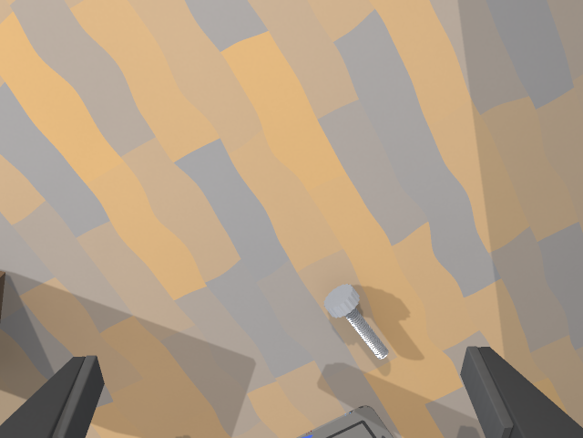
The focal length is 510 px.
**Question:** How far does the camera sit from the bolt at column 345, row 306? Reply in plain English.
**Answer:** Its depth is about 136 mm.

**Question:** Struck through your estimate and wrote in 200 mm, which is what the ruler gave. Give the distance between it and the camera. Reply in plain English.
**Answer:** Using the given value, 200 mm.

